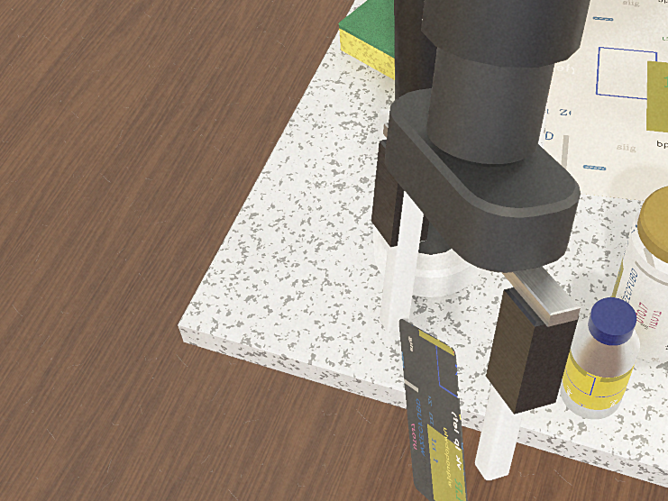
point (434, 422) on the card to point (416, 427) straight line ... 0.022m
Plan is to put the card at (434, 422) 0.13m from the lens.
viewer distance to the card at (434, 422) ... 0.444m
